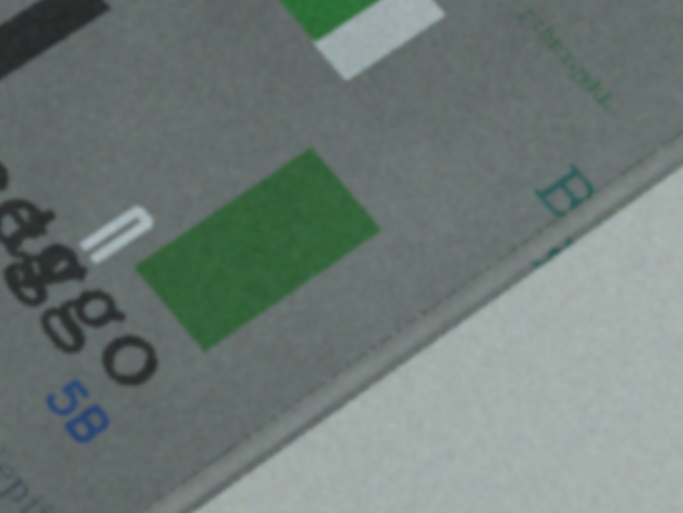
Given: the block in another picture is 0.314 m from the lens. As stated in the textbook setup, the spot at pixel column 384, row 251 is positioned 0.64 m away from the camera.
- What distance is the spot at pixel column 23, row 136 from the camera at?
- 0.64 m
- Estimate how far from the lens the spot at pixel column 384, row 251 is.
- 0.64 m
